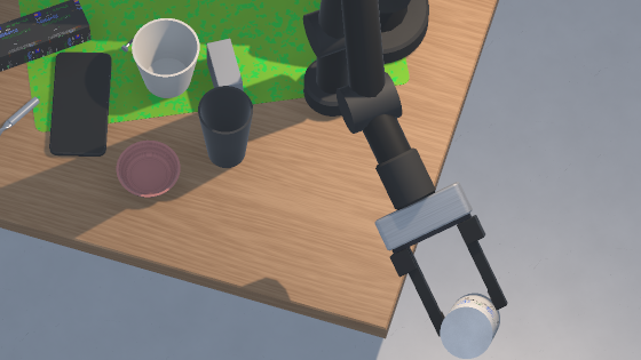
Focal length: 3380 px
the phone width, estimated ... 0.2 feet.
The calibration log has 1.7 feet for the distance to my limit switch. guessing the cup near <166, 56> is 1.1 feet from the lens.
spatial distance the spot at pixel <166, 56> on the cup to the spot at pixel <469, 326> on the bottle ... 2.2 feet.
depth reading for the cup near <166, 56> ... 14.1 feet.
